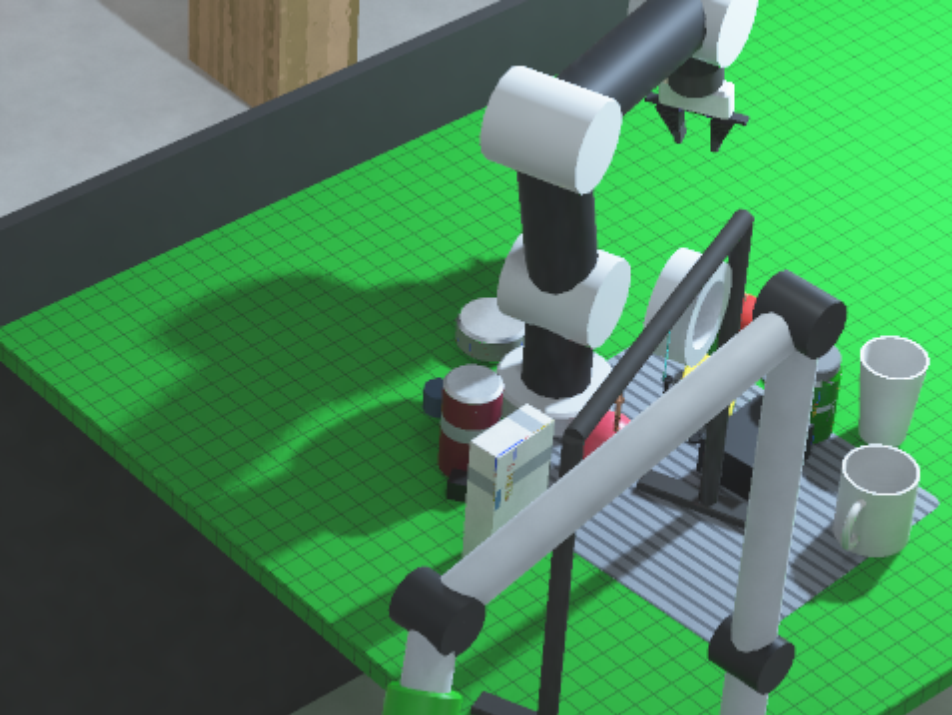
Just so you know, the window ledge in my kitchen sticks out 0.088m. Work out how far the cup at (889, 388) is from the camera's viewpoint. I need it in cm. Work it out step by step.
Actual size ≈ 6.4 cm
Opposite edges: (861, 390), (919, 392)
Apparent size = √((919 − 861)² + (392 − 390)²) = 58 px
Focal length ≈ 3670 px
Depth = focal length × actual size / apparent size = 3670 × 6.4 / 58 = 405.0 cm
